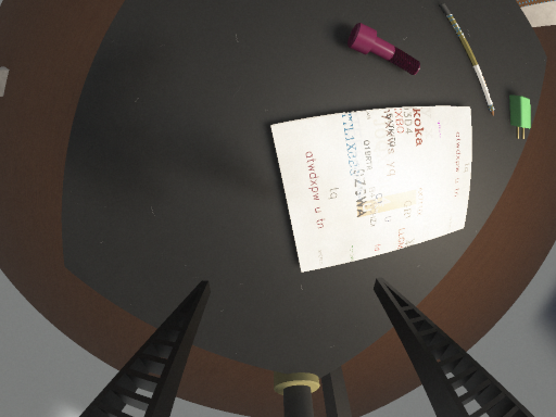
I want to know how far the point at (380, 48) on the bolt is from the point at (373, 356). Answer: 266 cm
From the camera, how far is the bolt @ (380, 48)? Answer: 13 cm
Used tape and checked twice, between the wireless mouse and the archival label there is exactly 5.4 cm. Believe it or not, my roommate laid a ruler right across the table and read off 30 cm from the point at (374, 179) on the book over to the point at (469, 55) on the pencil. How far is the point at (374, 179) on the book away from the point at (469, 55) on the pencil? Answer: 30 cm
